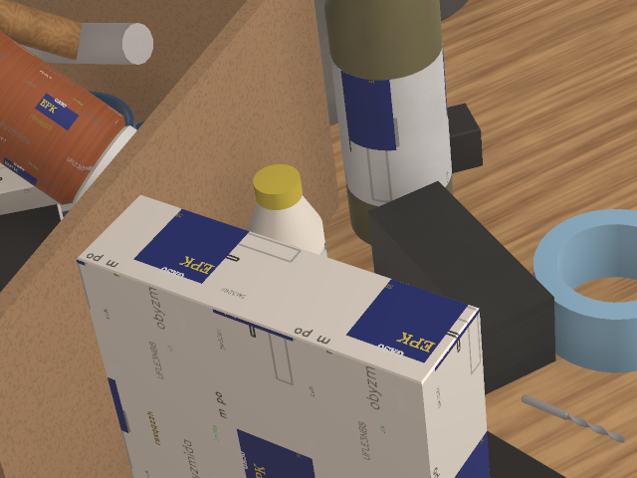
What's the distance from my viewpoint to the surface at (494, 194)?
~128.3 centimetres
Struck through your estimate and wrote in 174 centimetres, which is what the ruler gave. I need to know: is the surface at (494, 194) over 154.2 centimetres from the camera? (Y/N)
Y
